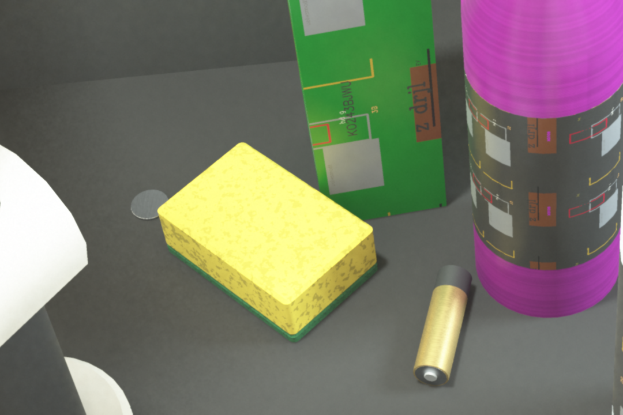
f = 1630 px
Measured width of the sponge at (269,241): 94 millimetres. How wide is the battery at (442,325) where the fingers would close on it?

22 millimetres

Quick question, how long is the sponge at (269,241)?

137 millimetres

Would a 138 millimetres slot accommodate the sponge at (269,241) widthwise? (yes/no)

yes

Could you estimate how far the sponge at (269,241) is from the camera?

1101 millimetres

